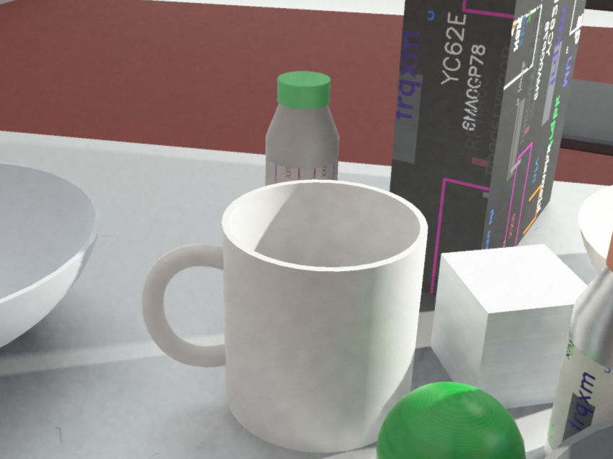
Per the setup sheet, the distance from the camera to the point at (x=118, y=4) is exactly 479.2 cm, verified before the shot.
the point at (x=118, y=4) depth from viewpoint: 479.2 cm.
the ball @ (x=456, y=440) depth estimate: 29.4 cm.
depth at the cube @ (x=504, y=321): 36.6 cm.
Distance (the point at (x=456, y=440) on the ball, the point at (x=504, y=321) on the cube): 8.7 cm.
